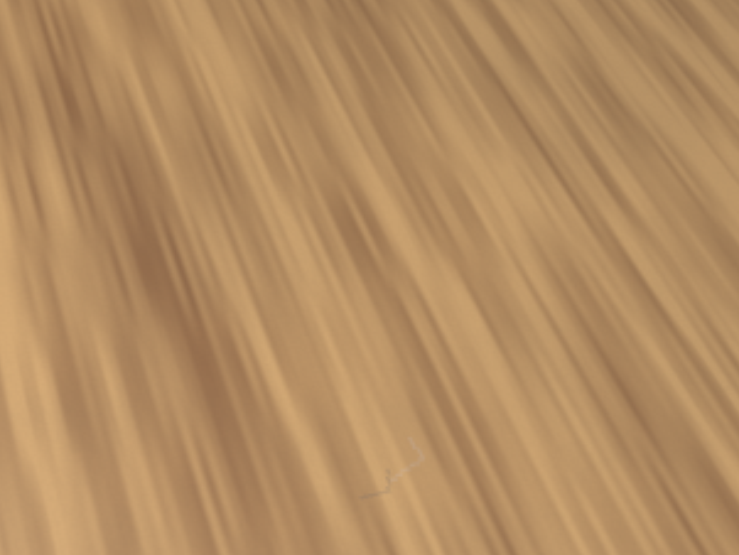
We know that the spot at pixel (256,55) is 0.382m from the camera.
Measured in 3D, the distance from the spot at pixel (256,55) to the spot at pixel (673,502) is 0.189m.
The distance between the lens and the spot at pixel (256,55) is 0.382m.
